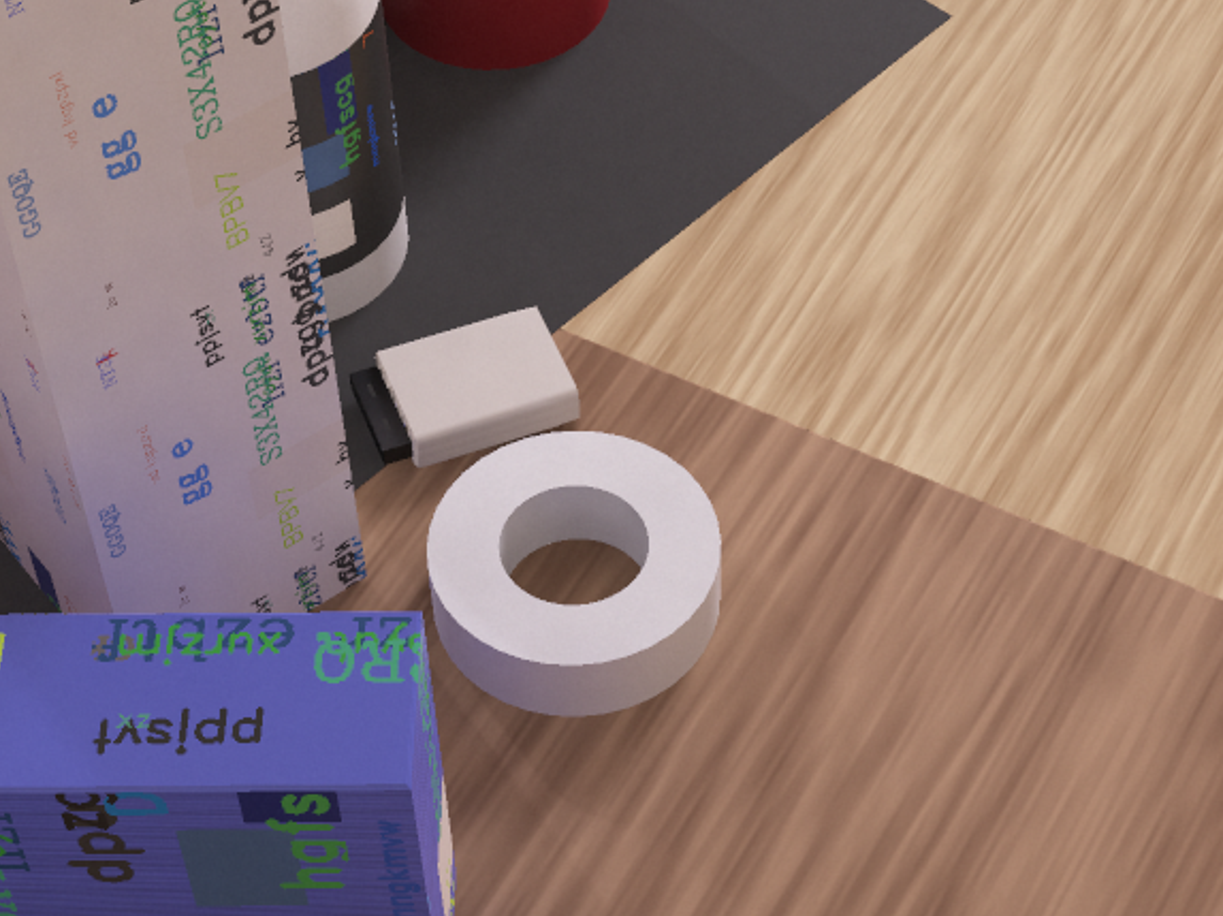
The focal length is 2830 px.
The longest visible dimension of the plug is 0.046 m.
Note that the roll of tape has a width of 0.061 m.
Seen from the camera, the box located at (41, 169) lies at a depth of 0.474 m.
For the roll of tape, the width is 0.061 m.
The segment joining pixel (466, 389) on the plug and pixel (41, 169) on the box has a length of 0.173 m.
